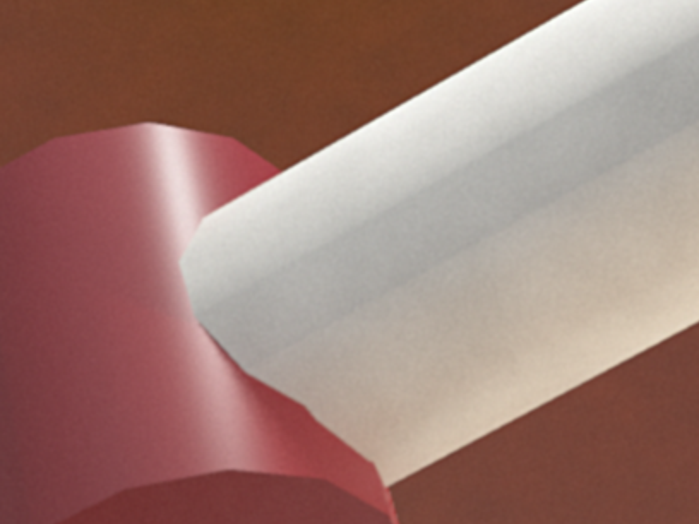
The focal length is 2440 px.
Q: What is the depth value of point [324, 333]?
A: 19 inches
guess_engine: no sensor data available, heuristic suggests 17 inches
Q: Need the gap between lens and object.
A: 19 inches
